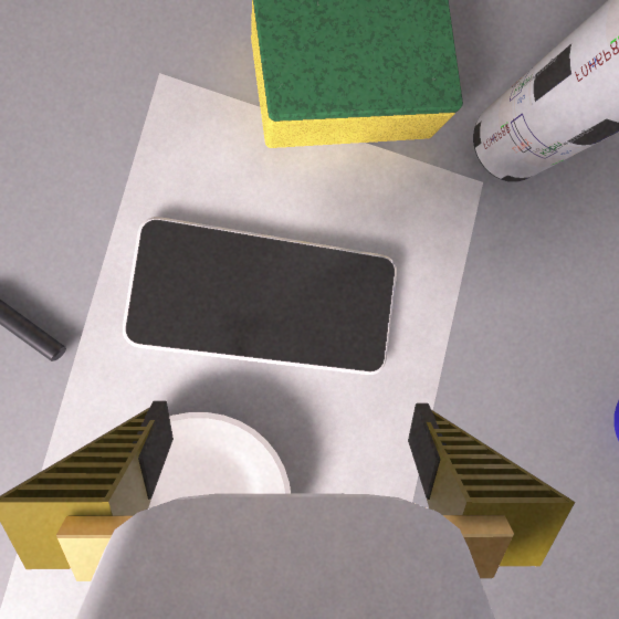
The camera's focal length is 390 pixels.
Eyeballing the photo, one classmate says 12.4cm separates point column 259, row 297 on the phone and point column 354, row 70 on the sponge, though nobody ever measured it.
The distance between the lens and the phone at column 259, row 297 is 22.2cm.
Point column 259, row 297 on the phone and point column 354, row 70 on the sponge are 13cm apart.
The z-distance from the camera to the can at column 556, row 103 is 18.9cm.
